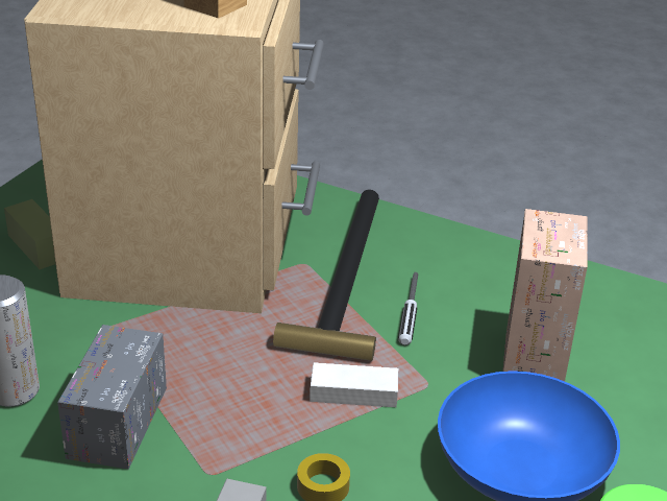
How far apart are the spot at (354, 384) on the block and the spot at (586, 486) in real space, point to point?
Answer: 25.4 cm.
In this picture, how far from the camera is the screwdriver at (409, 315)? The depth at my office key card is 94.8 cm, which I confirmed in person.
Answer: 127.8 cm.
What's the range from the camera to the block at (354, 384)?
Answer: 116.6 cm.
